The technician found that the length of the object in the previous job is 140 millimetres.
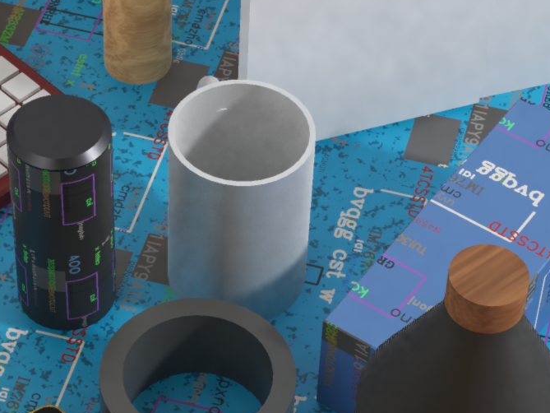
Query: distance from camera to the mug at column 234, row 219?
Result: It's about 1122 millimetres away.
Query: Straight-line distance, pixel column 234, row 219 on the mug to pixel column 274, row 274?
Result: Looks like 54 millimetres.
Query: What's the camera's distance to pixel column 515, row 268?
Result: I'd estimate 810 millimetres.
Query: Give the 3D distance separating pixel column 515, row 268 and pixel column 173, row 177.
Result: Estimated: 355 millimetres.
